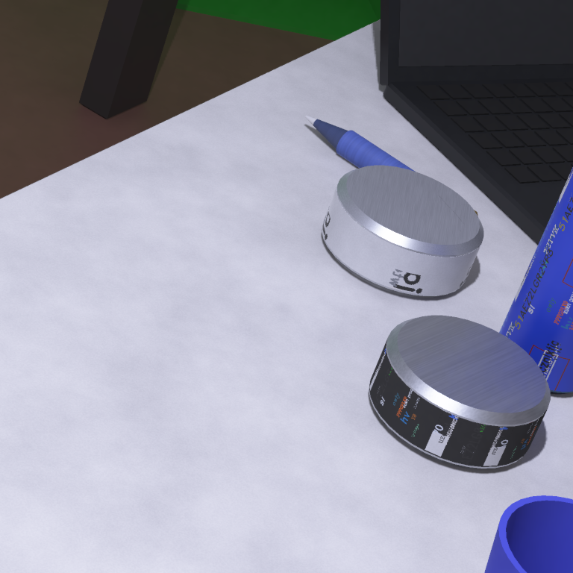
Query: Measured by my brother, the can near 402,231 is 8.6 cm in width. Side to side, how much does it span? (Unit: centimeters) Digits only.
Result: 8.6
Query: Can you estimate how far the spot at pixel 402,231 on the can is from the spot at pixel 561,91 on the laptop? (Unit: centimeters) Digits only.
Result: 33
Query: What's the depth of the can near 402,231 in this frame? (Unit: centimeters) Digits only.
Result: 108.9
